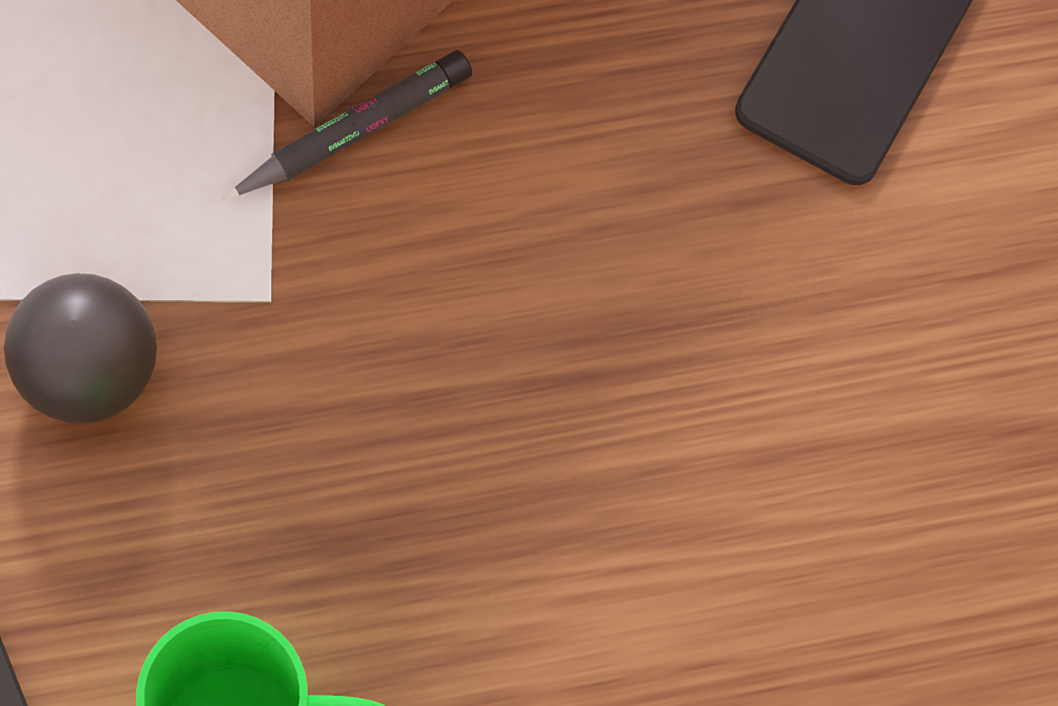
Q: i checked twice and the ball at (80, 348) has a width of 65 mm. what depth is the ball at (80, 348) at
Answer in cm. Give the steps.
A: Actual span = 6.5 cm, as given
Endpoints: (14, 311), (146, 385)
Span in the image = √((146 − 14)² + (385 − 311)²) = 151 px
Focal length ≈ 2530 px
Depth = focal length × actual span / span in the image = 2530 × 6.5 / 151 = 108.9 cm
